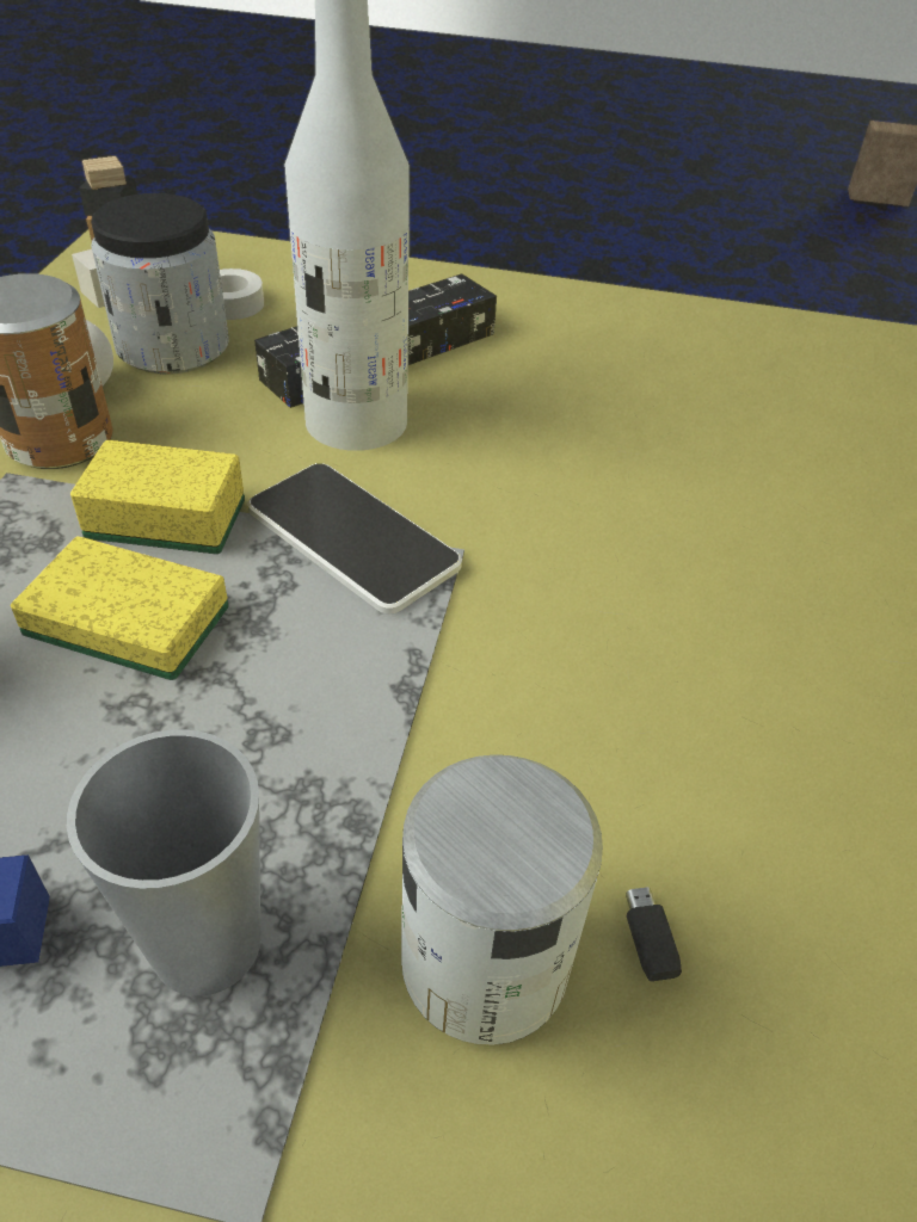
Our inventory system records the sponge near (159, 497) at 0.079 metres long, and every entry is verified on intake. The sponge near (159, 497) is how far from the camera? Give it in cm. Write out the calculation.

Actual span ≈ 7.9 cm (as stated)
Opposite edges: (75, 487), (241, 506)
Apparent span = sqrt((241 - 75)^2 + (506 - 487)^2) = 167 px
Focal length ≈ 970 px
Depth = focal length * actual span / apparent span = 970 * 7.9 / 167 = 45.9 cm
